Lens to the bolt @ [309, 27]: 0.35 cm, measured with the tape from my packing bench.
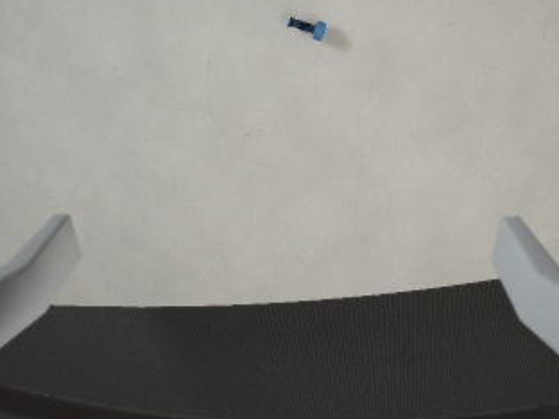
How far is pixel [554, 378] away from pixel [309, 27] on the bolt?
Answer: 1.758 meters
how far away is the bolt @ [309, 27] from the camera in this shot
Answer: Roughly 0.35 meters. The 0.35 cm figure must have the wrong number or unit.
